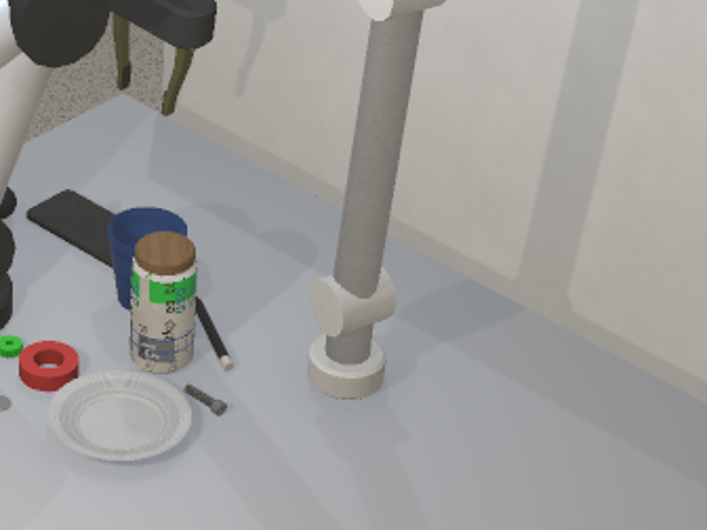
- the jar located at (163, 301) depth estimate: 7.9 feet
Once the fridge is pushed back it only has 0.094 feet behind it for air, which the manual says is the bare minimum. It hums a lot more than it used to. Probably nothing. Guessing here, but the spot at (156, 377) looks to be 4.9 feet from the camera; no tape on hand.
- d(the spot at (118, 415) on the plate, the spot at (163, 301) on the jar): 0.4 feet
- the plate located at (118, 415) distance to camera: 7.9 feet
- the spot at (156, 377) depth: 8 feet
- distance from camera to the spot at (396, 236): 9.3 feet
